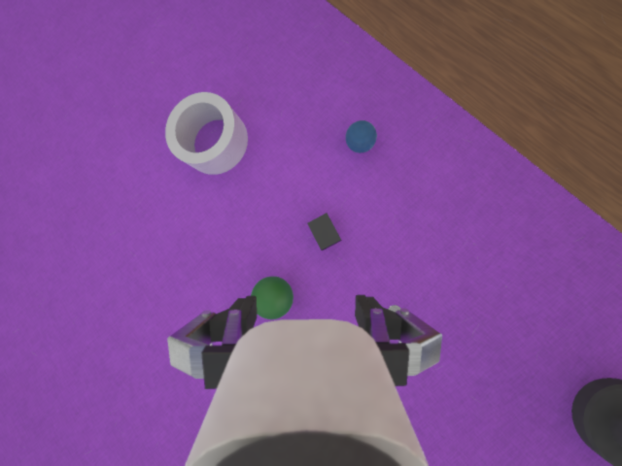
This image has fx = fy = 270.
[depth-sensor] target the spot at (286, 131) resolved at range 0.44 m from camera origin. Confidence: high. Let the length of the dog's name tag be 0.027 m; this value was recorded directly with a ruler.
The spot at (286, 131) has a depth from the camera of 0.44 m.
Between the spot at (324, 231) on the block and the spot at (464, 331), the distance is 0.23 m.
